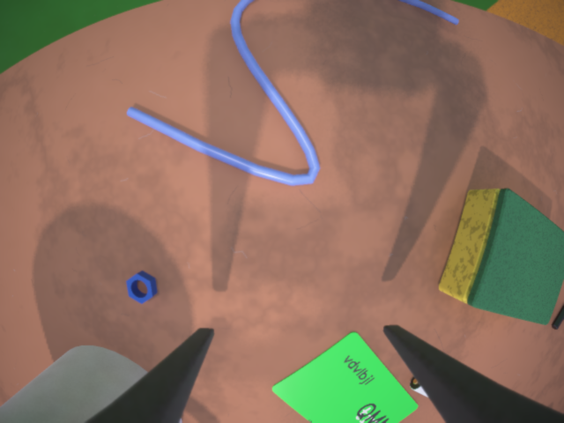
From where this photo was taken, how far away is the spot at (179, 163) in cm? 11.7 centimetres.
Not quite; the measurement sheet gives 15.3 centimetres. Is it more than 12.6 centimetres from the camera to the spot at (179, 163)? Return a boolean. True
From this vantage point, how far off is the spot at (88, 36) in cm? 14.3 centimetres.
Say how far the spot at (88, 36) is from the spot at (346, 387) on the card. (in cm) 32.6 centimetres.
